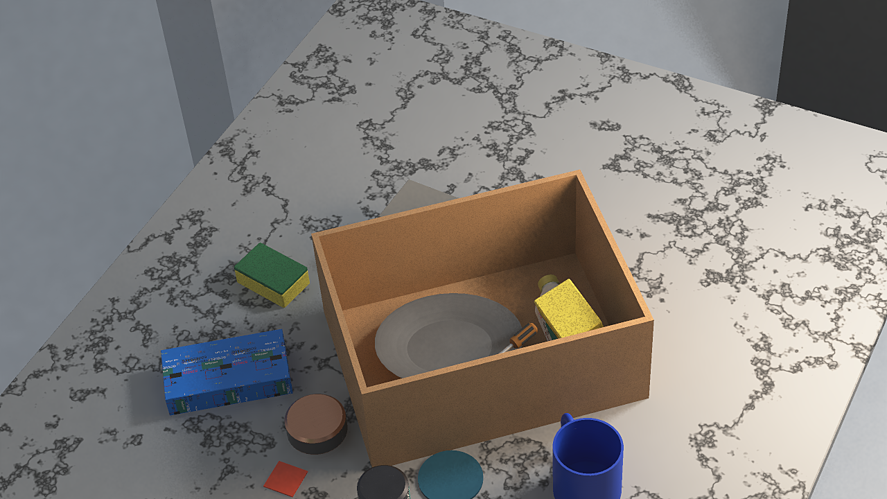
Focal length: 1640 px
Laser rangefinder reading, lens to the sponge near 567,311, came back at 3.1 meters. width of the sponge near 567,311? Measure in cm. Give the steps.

Depth ≈ 310.0 cm (given)
Endpoints: (549, 327), (586, 301)
Size in pixels = √((586 − 549)² + (327 − 301)²) = 45 px
True size = depth × size in pixels ÷ focal length = 310.0 × 45 ÷ 1640 = 8.5 cm
